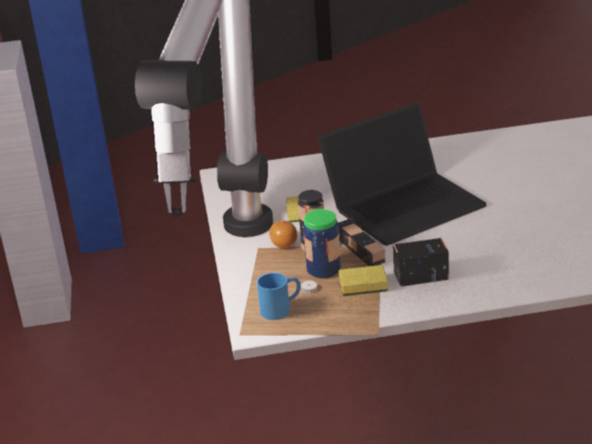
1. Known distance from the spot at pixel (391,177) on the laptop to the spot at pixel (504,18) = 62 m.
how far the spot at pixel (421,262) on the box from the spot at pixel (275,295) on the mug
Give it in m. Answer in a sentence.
That's roughly 0.35 m.
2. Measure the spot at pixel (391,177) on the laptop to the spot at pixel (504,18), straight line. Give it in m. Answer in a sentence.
About 3.63 m, going by the photo. Is 62 m a typo?
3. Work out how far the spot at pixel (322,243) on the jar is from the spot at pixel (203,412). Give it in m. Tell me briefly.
Estimated: 1.11 m.
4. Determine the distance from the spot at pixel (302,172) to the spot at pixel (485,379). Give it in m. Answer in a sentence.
It comes to 0.96 m.
